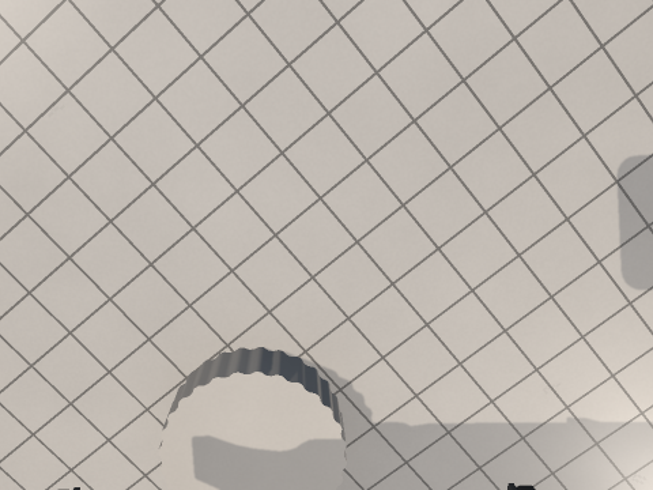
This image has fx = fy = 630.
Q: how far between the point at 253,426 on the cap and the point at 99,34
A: 9.6 cm
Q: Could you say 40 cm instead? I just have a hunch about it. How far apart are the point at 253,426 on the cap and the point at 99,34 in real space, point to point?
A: 9.6 cm
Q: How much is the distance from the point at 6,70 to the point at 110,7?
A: 2.8 cm
